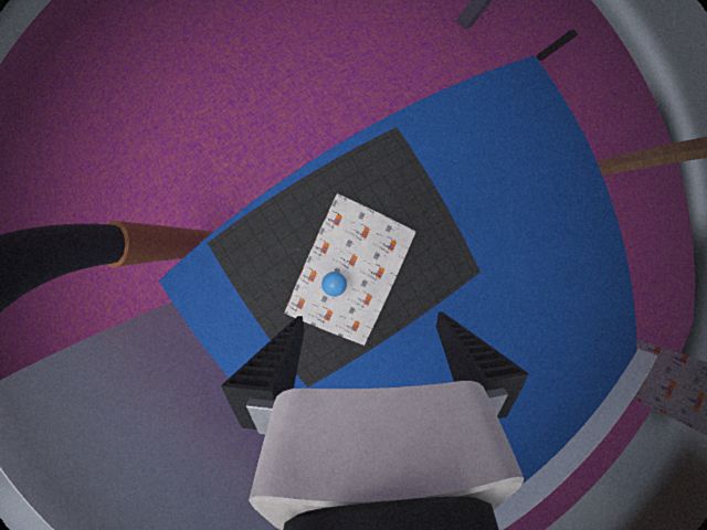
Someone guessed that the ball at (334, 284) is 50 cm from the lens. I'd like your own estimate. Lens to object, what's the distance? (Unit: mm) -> About 401 millimeters from the camera.
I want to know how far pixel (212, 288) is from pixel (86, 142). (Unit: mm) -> That's roughly 1445 millimeters.
